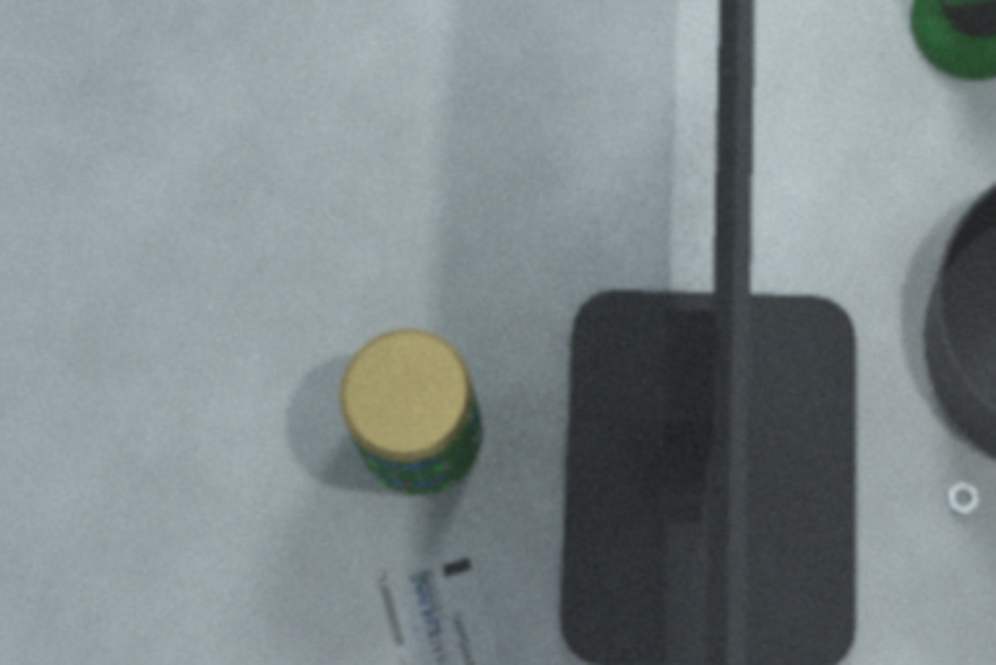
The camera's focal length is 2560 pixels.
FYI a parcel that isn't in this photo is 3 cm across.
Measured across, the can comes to 7 cm.
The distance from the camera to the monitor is 151 cm.
